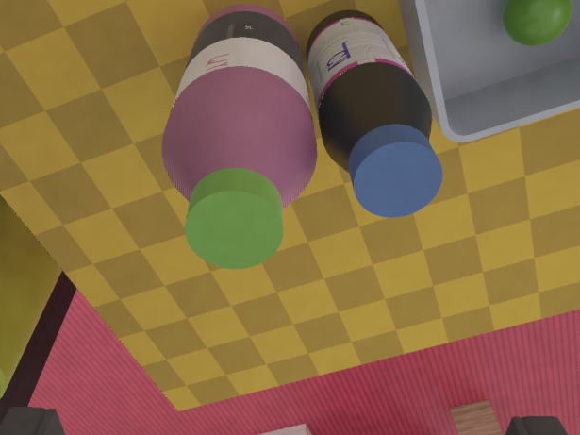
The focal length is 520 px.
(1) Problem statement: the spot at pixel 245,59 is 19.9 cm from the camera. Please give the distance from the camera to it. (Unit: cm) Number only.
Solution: 19.9
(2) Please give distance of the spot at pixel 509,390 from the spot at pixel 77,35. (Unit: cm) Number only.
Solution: 155
